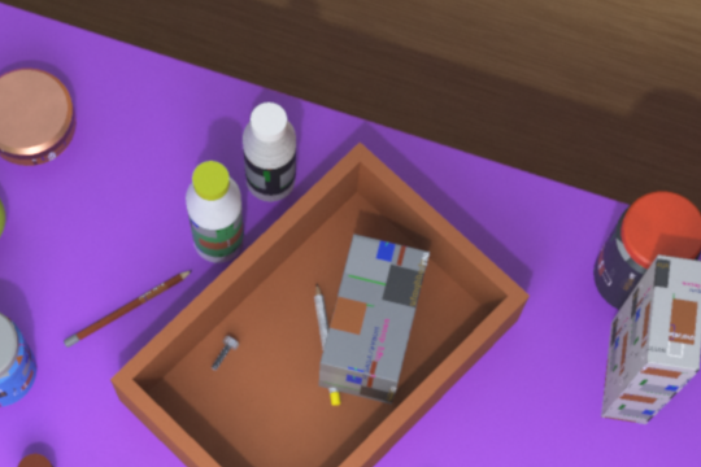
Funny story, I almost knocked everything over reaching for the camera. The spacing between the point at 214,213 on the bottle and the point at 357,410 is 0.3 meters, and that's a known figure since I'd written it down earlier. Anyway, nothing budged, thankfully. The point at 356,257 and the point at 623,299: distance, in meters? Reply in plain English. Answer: The segment joining the point at 356,257 and the point at 623,299 has a length of 0.3 meters.
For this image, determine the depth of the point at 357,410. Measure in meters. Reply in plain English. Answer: In camera coordinates, the point at 357,410 has a depth of 1.9 meters.
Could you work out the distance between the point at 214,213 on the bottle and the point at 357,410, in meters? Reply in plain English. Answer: The Euclidean distance from the point at 214,213 on the bottle to the point at 357,410 measures 0.3 meters.
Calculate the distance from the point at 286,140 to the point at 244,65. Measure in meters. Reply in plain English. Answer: The distance from the point at 286,140 to the point at 244,65 is 1.1 meters.
